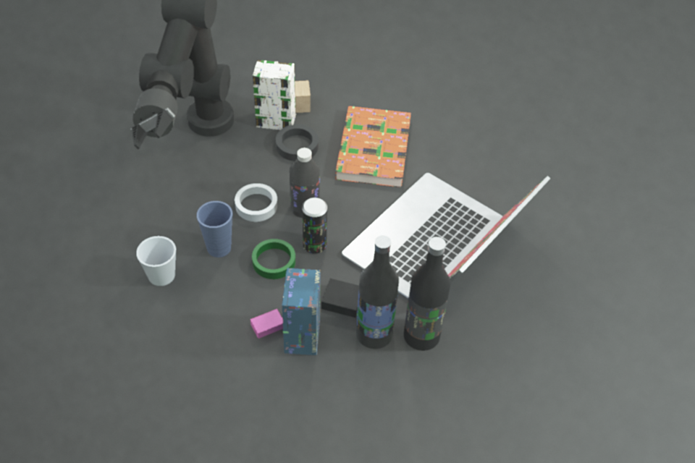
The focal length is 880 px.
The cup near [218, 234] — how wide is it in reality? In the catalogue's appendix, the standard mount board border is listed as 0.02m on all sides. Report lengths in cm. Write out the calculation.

Depth ≈ 186.2 cm
Edges: (200, 229), (231, 229)
Span in the image = 231 - 200 = 31 px
Real span = depth · span in the image / focal length = 186.2 · 31 / 880 = 6.6 cm
